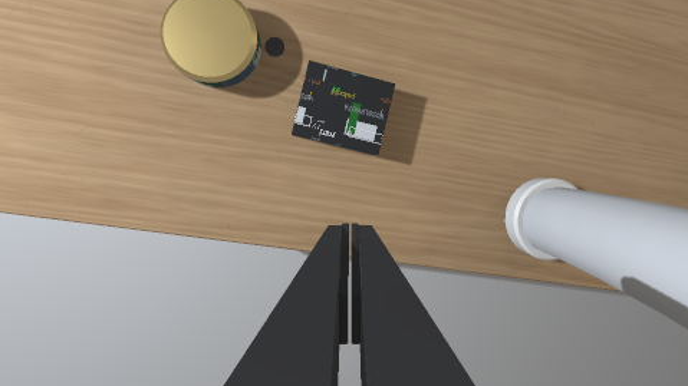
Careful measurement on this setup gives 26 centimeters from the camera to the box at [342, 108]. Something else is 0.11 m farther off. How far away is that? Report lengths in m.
0.37
